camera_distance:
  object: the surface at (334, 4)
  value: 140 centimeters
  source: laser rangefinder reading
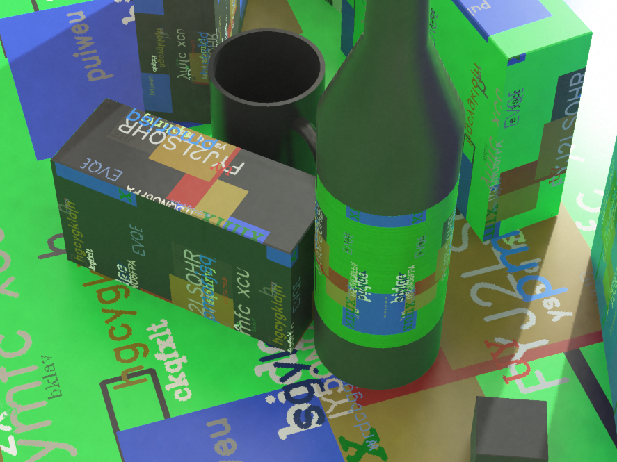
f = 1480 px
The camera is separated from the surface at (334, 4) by 140 centimeters.
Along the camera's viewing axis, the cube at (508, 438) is 102 centimeters out.
